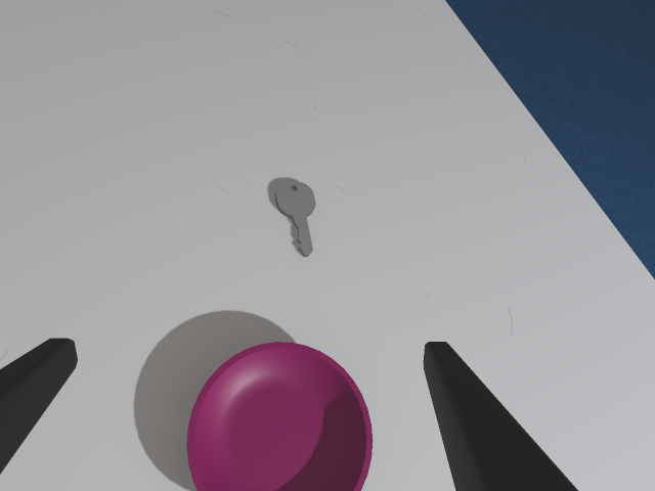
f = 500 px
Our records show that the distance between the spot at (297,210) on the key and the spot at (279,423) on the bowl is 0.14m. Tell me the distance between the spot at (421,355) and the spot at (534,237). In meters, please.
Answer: Straight line: 0.151m.
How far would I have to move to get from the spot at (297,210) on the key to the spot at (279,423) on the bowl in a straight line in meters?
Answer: 0.14m
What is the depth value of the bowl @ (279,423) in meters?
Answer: The camera is 0.279m from the bowl @ (279,423).
